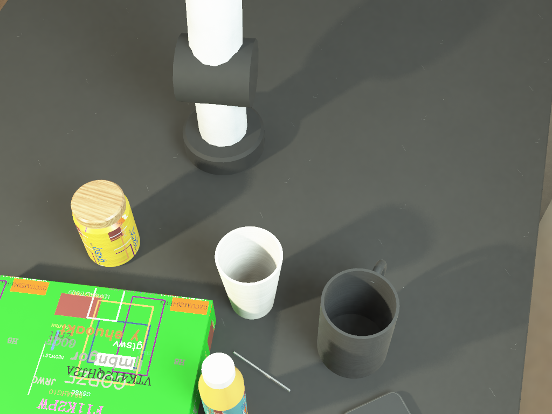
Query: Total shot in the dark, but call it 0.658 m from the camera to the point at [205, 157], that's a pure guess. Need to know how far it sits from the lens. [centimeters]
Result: 92.9 cm
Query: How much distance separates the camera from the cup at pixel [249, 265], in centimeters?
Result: 84 cm
